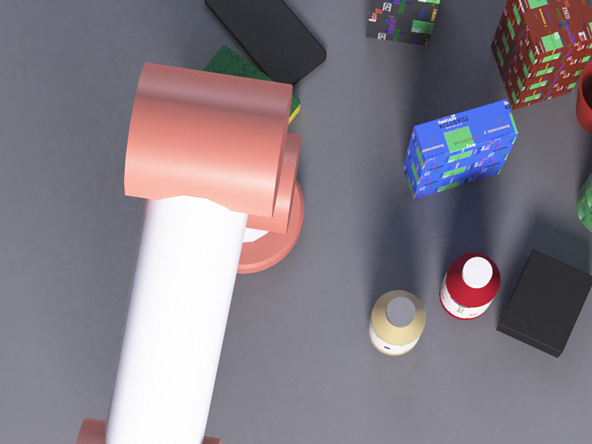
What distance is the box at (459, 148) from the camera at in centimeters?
203
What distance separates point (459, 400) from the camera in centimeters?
216
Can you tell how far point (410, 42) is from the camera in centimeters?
224
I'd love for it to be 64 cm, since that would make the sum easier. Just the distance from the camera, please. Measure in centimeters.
224
